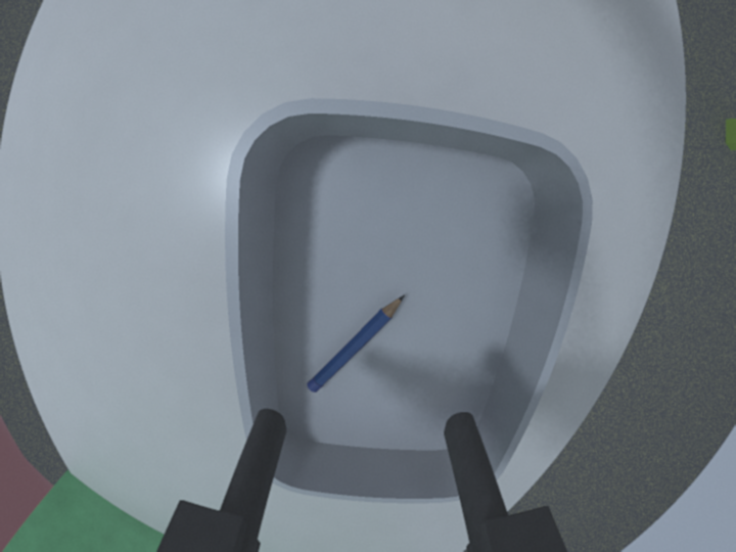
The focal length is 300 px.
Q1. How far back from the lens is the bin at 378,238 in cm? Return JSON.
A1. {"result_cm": 17.5}

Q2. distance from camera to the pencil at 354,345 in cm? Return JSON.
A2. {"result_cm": 18.4}

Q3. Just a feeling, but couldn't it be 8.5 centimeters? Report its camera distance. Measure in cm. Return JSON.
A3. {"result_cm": 18.4}

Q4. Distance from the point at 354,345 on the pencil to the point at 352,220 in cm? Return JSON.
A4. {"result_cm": 7.6}

